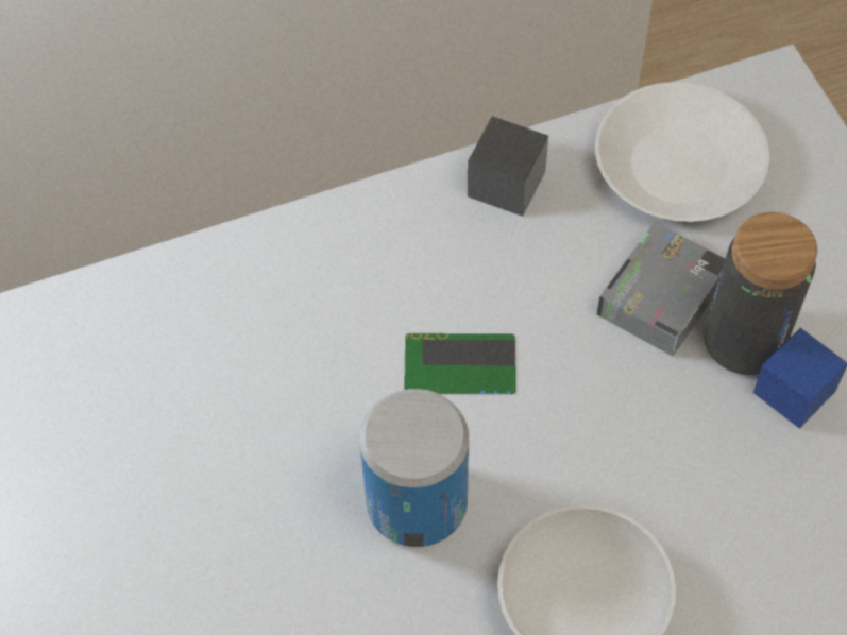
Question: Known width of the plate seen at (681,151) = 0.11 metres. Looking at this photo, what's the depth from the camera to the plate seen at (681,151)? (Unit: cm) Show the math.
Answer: Actual size: about 11.0 cm (from the question)
Opposite edges: (595, 151), (768, 151)
Size in pixels = 768 - 595 = 173 px
Focal length: about 1540 px
Depth = focal length * actual size / size in pixels = 1540 * 11.0 / 173 = 97.9 cm
